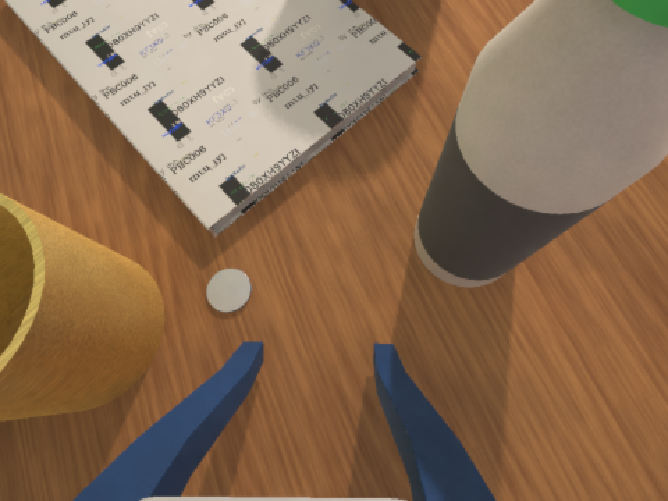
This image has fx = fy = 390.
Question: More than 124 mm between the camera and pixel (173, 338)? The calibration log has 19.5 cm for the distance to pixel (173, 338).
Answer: yes

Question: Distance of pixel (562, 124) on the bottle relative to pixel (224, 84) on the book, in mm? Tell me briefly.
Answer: I get 192 mm.

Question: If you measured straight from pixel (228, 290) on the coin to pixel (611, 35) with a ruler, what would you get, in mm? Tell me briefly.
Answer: 175 mm

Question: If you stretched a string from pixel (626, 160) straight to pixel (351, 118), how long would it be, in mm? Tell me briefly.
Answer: 159 mm

